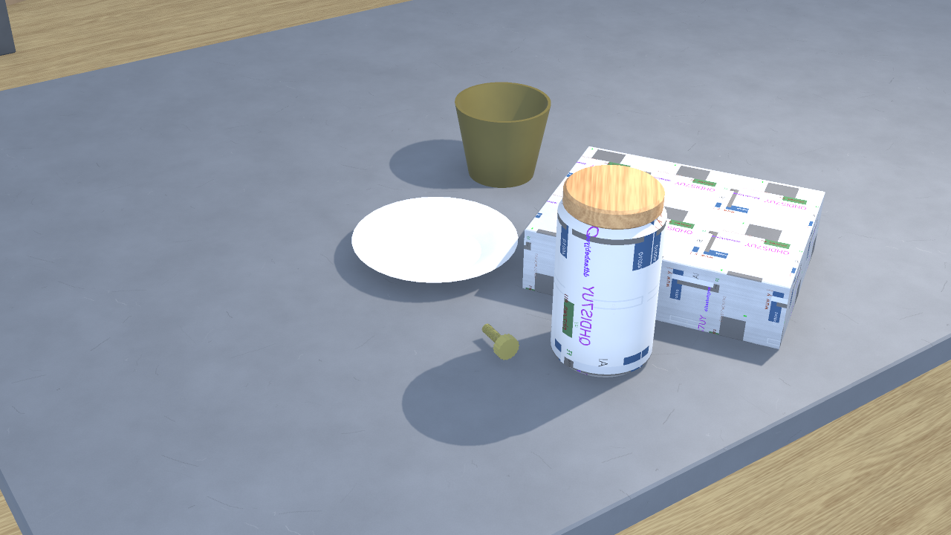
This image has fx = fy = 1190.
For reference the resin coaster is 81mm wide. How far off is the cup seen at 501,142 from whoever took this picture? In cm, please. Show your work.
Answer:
True size ≈ 7.7 cm
Edges: (461, 134), (543, 134)
Size in pixels = 543 - 461 = 82 px
Distance from the camera = focal length · true size / size in pixels = 1190 · 7.7 / 82 = 111.7 cm
